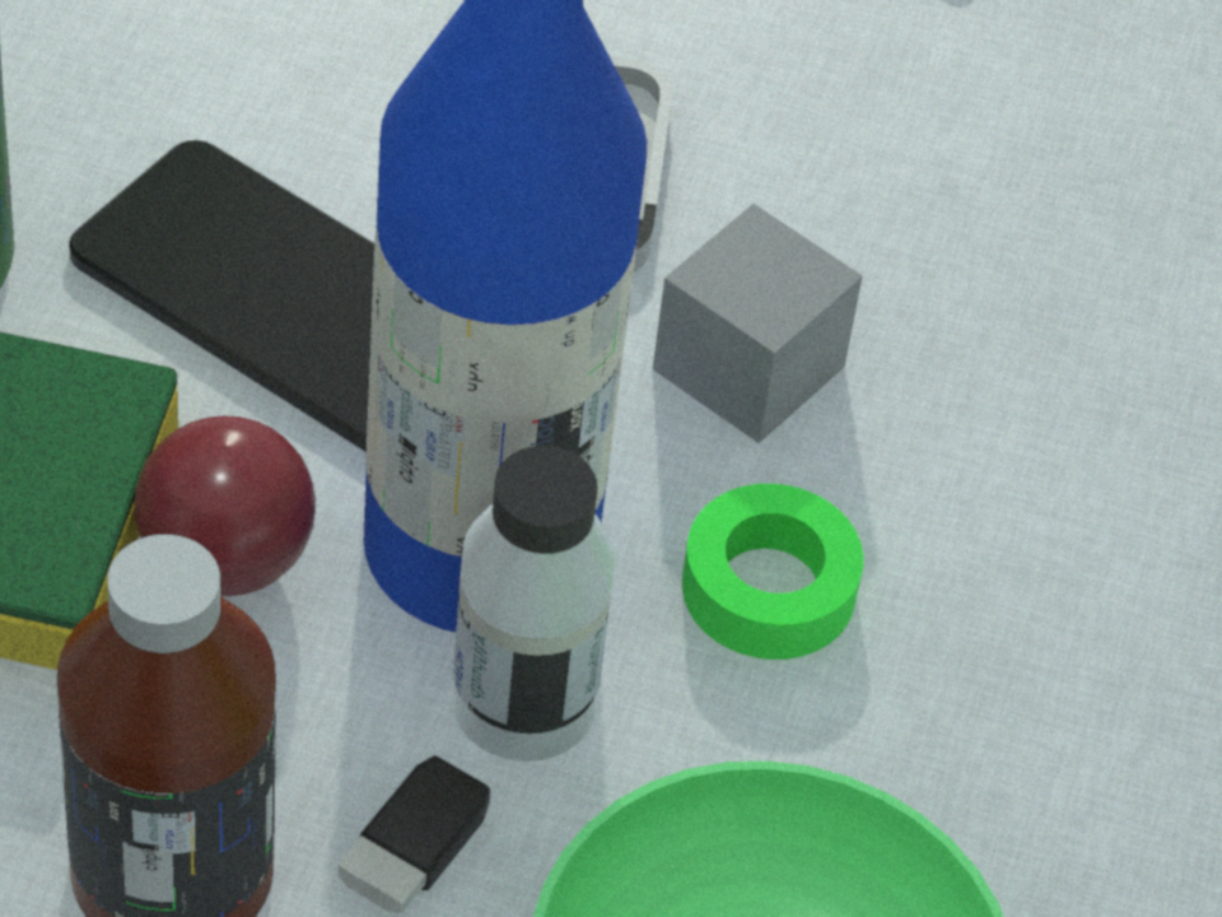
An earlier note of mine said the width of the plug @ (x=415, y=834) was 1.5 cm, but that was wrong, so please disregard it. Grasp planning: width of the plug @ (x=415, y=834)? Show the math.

Depth ≈ 109.0 cm
Edge pixels: (382, 807), (449, 861)
Apparent size = √((449 - 382)² + (861 - 807)²) = 86 px
Focal length ≈ 3650 px
Real size = depth · apparent size / focal length = 109.0 · 86 / 3650 = 2.6 cm
